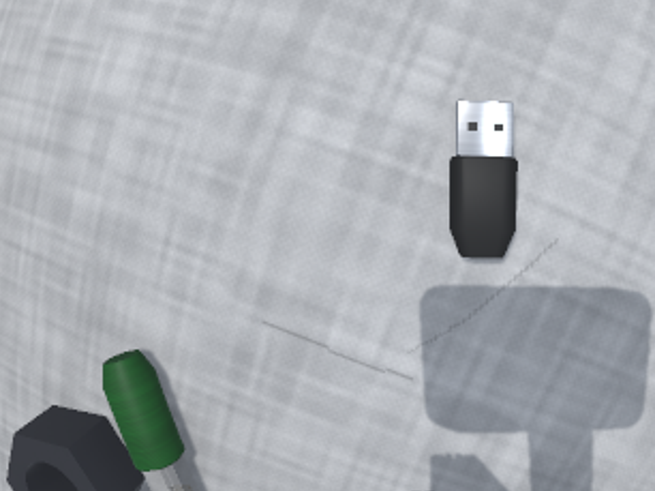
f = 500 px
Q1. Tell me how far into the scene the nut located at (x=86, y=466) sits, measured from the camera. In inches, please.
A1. 4.7 inches

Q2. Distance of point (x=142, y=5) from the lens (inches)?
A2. 4.7 inches

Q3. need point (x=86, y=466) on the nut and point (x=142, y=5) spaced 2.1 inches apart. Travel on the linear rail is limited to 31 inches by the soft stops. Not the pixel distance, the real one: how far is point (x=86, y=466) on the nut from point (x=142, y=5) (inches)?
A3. 4.8 inches

